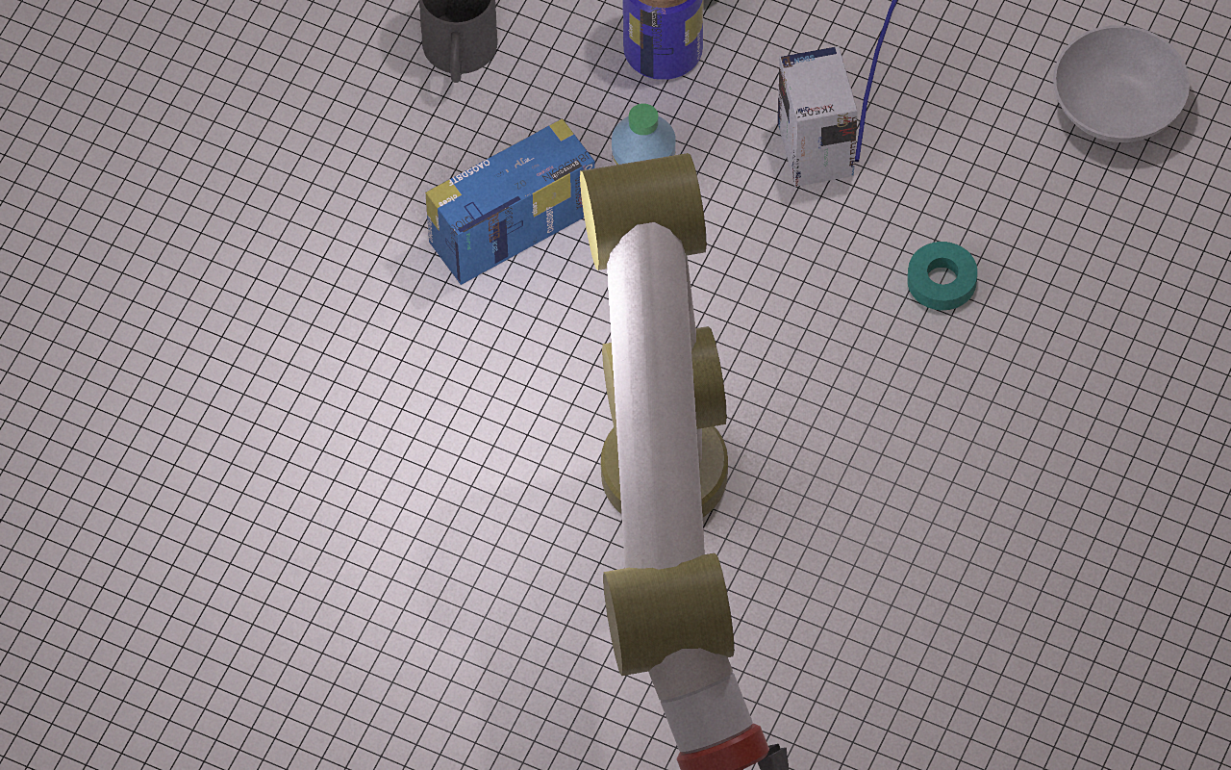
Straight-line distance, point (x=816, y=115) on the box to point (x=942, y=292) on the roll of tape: 22 cm.
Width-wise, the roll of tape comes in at 7 cm.
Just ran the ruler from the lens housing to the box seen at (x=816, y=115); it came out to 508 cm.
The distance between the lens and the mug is 519 cm.
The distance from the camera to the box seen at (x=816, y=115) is 508 cm.
